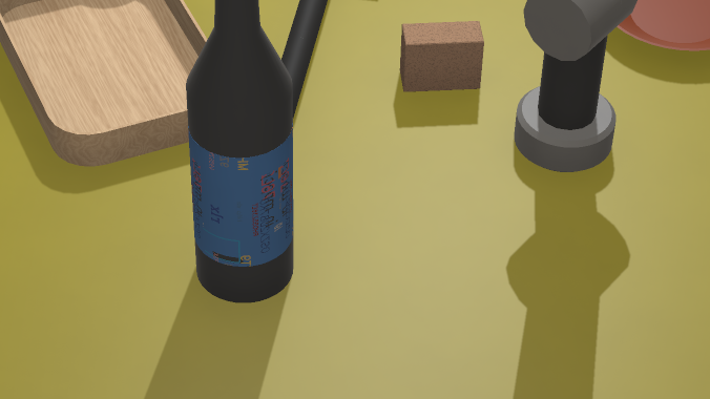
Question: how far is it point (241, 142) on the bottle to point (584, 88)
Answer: 0.33 m.

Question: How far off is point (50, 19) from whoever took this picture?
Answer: 1.67 m.

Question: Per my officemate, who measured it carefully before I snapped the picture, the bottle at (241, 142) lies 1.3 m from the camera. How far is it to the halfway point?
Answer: 0.65 m.

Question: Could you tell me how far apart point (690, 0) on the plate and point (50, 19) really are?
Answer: 0.58 m.

